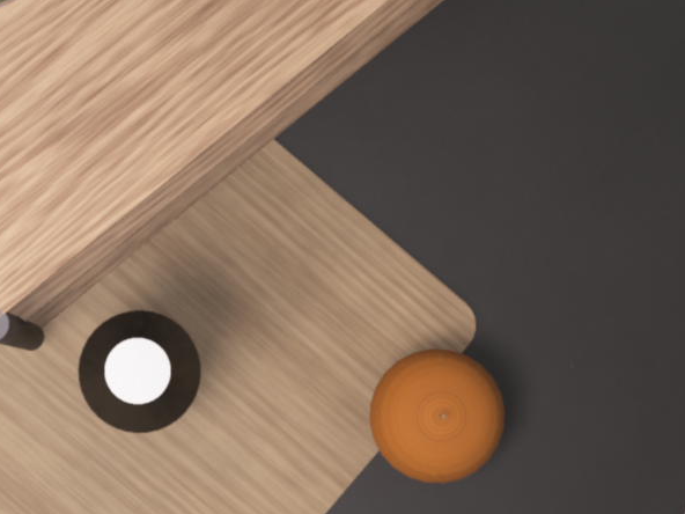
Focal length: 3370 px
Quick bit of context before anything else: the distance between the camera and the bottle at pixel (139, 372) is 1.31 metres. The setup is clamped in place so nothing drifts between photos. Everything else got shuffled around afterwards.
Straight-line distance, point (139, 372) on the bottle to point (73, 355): 0.2 metres.
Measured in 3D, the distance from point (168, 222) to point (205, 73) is 0.33 metres.
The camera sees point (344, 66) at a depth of 1.51 metres.
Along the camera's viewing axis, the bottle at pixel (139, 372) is 1.31 metres out.
